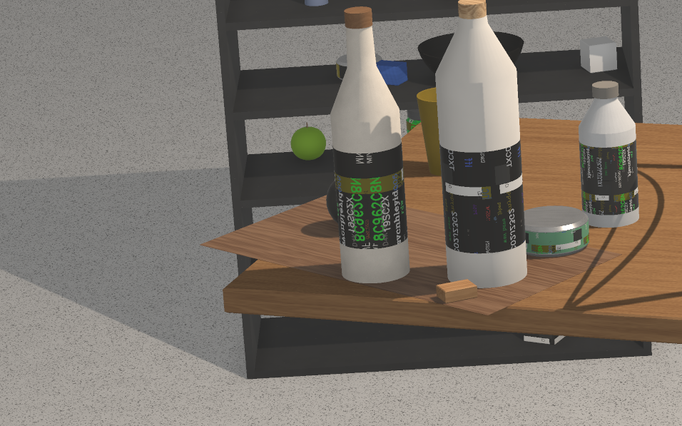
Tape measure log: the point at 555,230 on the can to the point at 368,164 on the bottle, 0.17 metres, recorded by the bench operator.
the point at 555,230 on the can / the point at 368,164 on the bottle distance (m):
0.17
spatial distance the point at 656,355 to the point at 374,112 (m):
1.71
